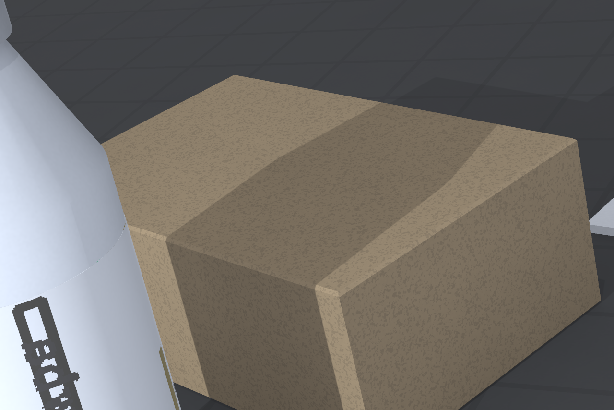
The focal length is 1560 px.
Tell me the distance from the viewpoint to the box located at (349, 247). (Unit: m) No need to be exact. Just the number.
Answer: 0.36
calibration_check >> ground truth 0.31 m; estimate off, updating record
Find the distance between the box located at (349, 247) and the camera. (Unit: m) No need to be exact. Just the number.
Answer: 0.31
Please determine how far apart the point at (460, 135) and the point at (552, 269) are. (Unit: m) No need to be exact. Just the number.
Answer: 0.04
